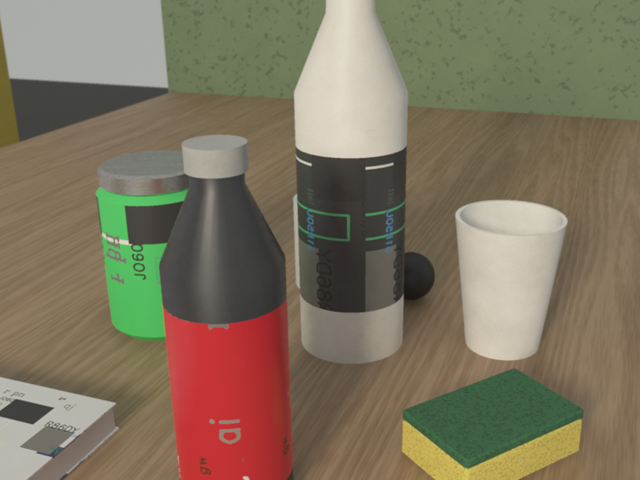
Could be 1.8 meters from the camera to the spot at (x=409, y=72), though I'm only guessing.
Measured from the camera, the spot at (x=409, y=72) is 1.393 meters away.
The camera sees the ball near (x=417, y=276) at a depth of 0.633 meters.
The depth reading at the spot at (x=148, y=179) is 0.552 meters.
